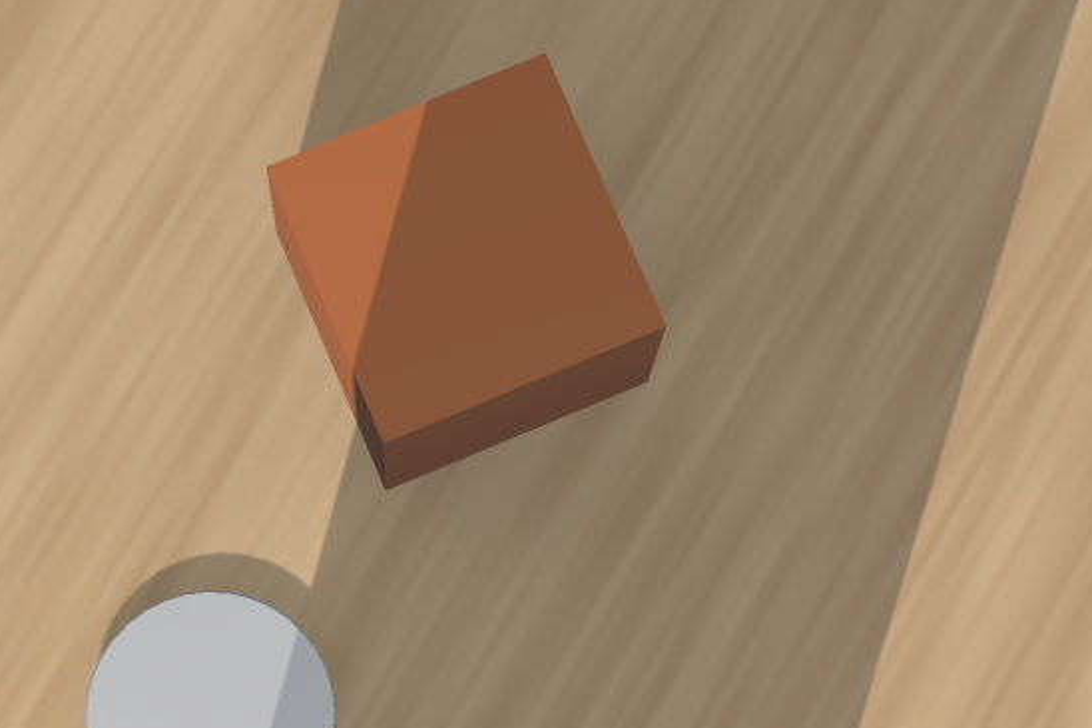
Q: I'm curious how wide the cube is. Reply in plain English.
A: The span of the cube from edge to edge is 3.1 cm.
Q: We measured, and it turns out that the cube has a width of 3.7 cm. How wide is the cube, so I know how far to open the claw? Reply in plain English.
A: The width of the cube is 3.7 cm.
